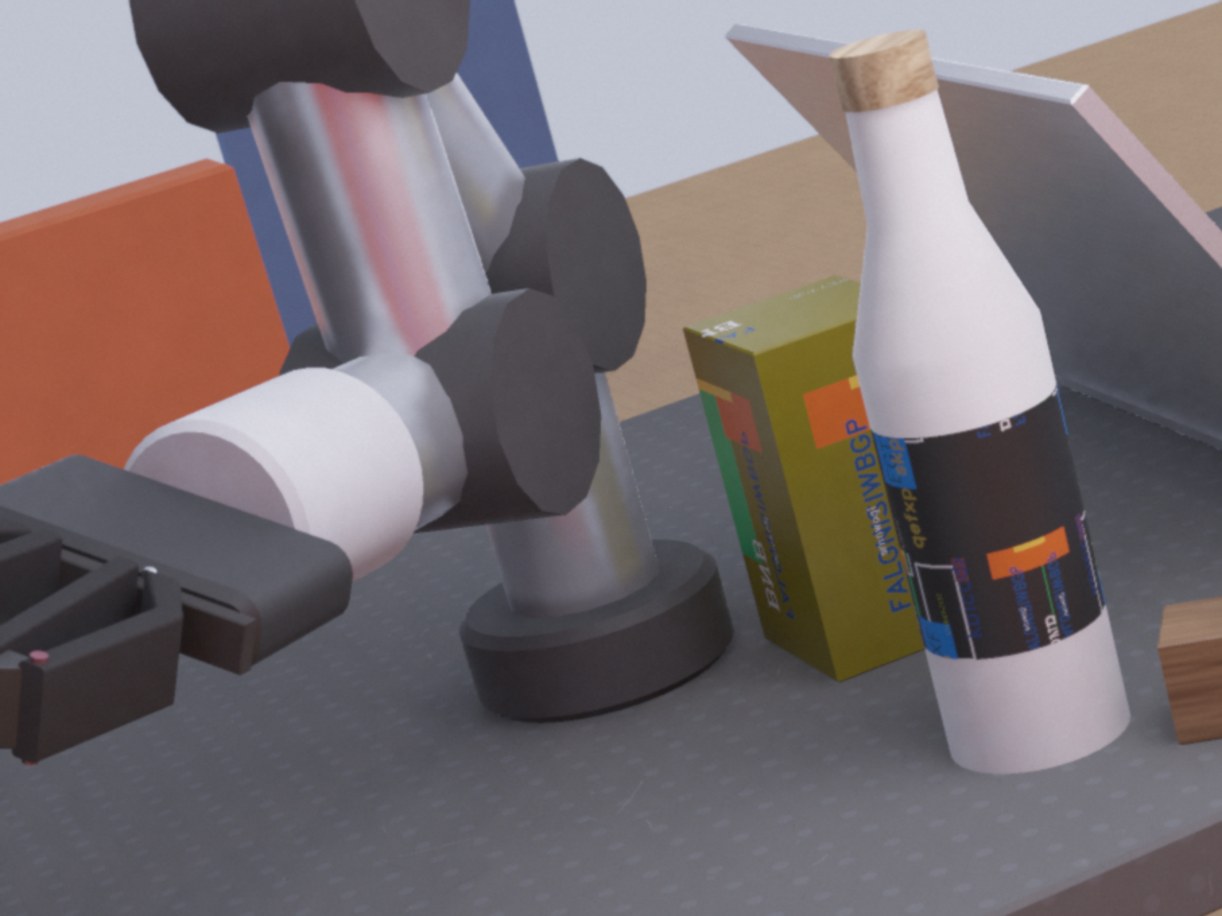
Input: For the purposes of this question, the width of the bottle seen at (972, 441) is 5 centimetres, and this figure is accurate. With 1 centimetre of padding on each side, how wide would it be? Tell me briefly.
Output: That comes to 7 centimetres.
